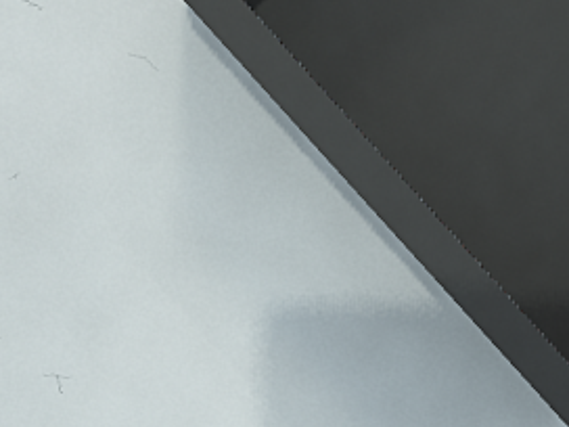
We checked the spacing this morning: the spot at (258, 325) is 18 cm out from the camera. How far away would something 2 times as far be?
Going by the figure you gave, it's 36 cm.
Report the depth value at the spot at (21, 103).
The camera sees the spot at (21, 103) at a depth of 18.1 cm.
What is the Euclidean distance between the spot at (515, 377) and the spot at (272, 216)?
Straight-line distance, the spot at (515, 377) to the spot at (272, 216): 5.3 cm.
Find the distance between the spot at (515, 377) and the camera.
The distance between the lens and the spot at (515, 377) is 17.6 cm.
